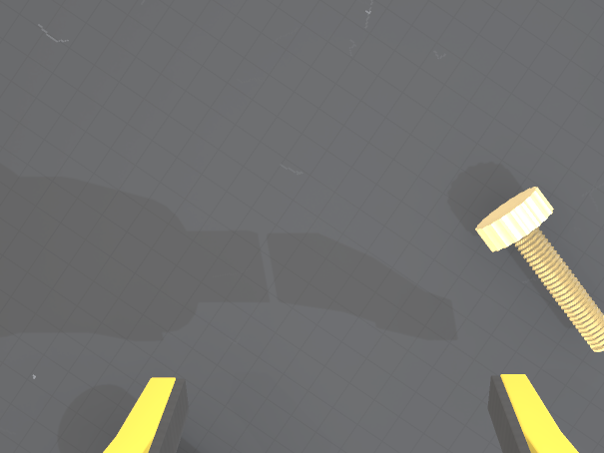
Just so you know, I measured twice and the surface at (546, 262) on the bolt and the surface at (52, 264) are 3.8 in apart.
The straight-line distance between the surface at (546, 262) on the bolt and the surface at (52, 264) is 3.8 in.
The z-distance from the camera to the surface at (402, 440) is 5 in.
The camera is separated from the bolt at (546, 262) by 4.5 in.
